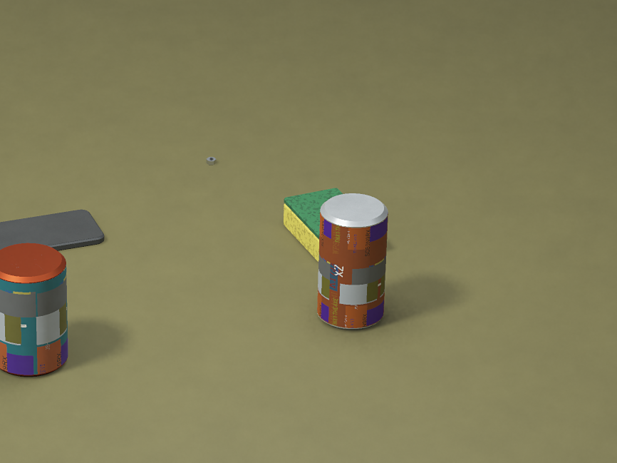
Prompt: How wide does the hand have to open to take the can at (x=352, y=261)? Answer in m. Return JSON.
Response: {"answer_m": 0.07}

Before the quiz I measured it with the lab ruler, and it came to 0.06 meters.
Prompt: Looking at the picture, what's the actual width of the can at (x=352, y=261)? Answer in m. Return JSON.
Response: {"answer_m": 0.06}

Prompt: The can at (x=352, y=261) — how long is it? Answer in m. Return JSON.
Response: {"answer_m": 0.12}

